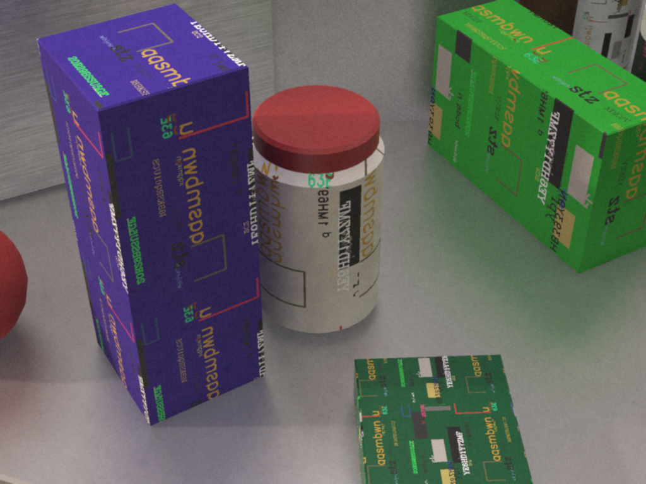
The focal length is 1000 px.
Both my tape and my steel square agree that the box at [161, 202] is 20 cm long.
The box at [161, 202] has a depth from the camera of 43.8 cm.
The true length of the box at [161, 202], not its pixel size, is 20 cm.
